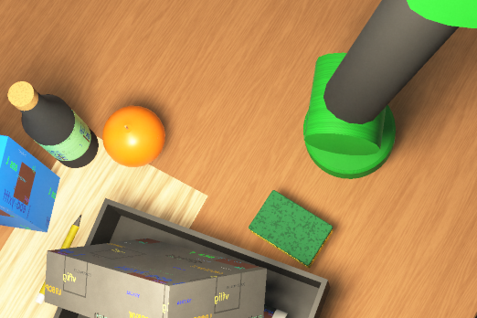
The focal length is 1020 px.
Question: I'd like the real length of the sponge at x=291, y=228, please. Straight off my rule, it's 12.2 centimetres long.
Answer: 12.2 centimetres

